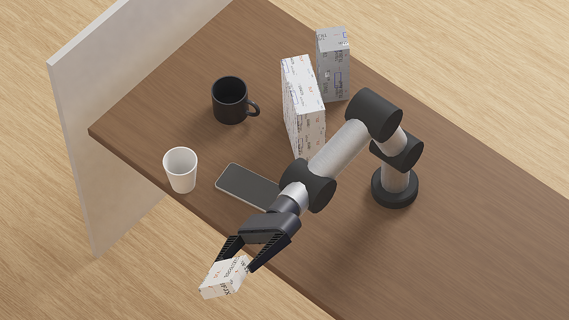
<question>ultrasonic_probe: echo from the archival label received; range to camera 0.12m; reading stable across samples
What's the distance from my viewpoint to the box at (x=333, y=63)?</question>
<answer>Roughly 3.75m</answer>
